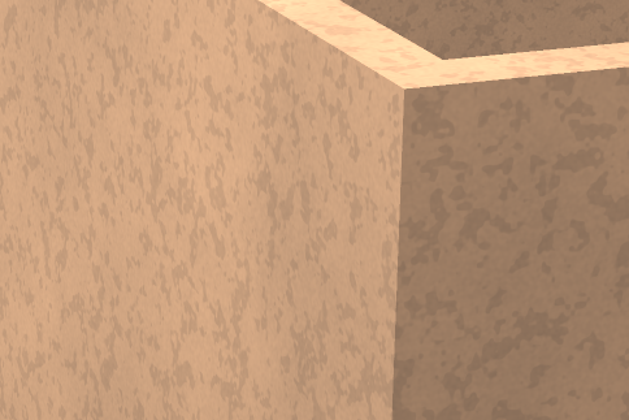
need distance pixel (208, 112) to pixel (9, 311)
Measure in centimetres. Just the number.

9.7

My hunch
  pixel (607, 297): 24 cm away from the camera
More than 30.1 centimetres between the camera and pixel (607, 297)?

yes

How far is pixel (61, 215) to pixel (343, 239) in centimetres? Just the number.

10.5

